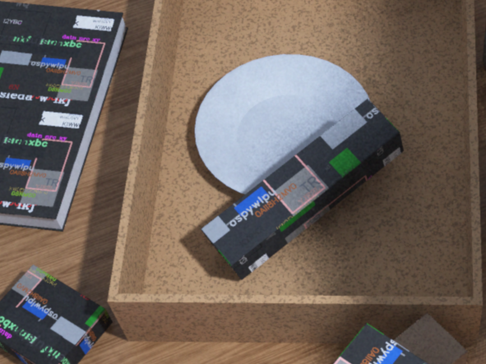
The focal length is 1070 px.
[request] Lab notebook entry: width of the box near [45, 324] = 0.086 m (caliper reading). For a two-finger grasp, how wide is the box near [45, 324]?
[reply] 0.086 m
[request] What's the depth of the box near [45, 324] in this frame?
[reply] roughly 0.894 m
